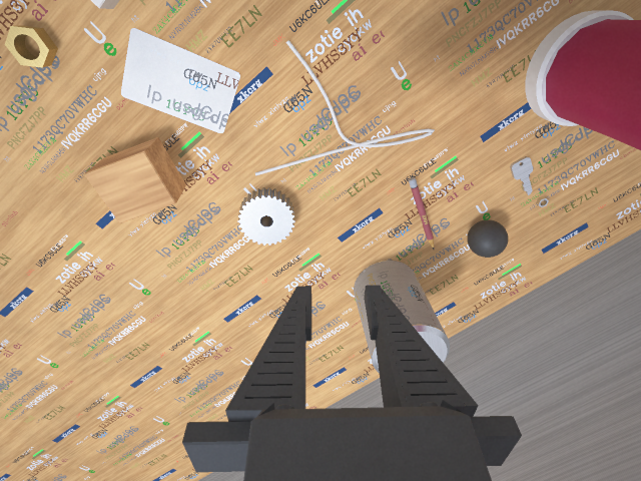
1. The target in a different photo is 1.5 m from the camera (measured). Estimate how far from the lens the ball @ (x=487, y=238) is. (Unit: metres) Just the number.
0.375
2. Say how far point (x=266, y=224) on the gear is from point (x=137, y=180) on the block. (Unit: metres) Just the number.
0.12
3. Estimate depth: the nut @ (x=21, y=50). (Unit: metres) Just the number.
0.279
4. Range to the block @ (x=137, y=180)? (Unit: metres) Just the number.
0.304
